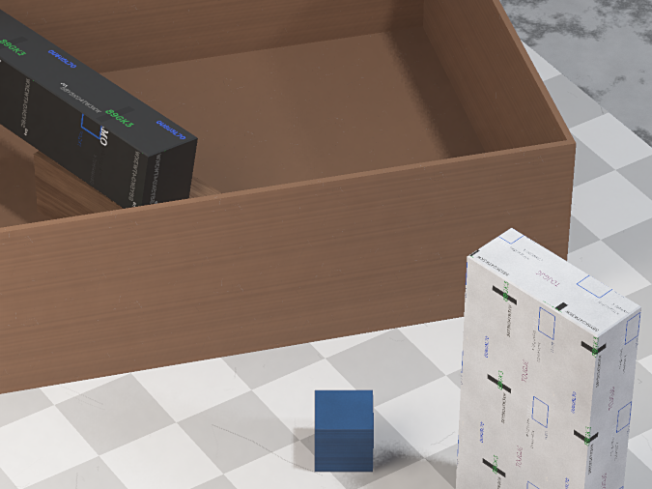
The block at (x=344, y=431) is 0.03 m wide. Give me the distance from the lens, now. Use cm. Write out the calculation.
True size = 3.0 cm (your figure)
Edges: (314, 431), (373, 431)
Size in pixels = 373 - 314 = 59 px
Focal length: about 2980 px
Depth = focal length * true size / size in pixels = 2980 * 3.0 / 59 = 151.5 cm
